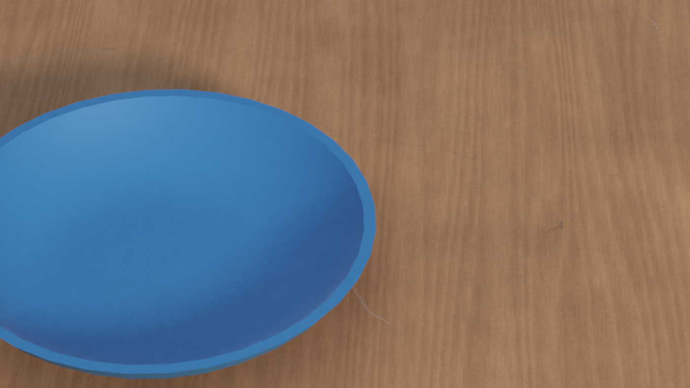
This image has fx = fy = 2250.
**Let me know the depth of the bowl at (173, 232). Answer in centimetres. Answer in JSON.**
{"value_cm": 59}

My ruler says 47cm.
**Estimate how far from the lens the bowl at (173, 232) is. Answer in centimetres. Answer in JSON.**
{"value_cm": 47}

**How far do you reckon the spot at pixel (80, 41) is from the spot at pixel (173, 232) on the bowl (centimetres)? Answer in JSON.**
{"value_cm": 8}

